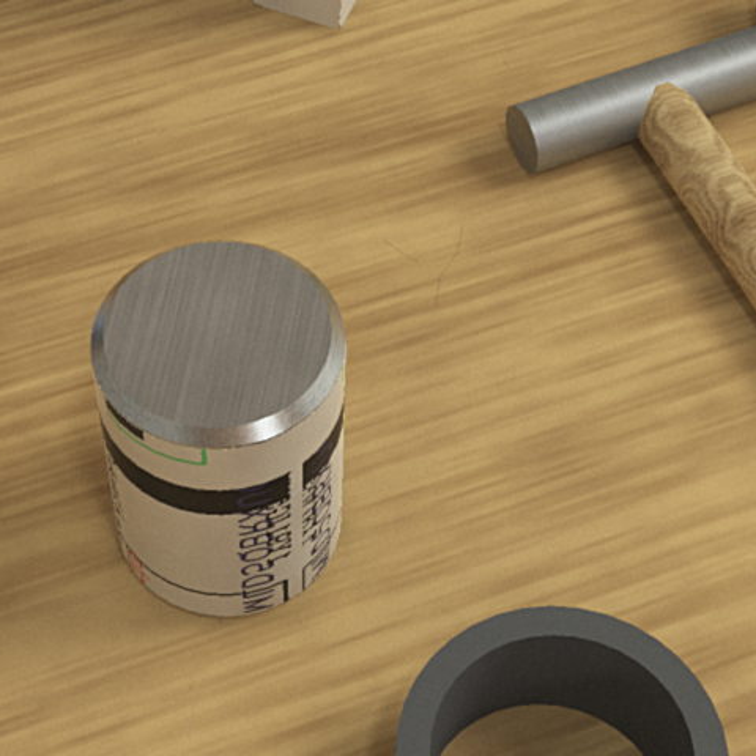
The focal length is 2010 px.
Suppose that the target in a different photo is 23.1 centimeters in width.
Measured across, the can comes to 7.1 centimeters.
